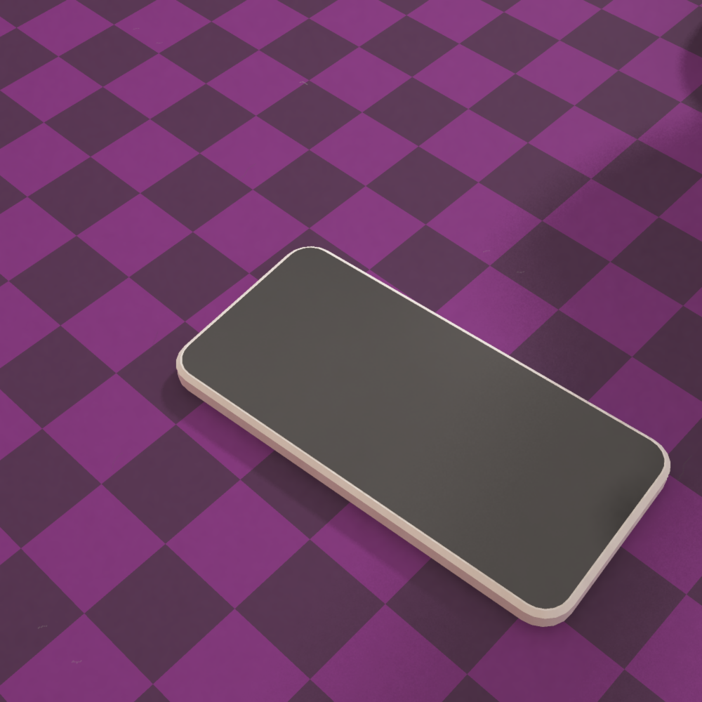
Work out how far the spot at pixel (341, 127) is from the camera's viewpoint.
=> 16.7 inches.
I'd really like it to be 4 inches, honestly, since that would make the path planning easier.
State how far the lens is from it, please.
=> 16.7 inches.
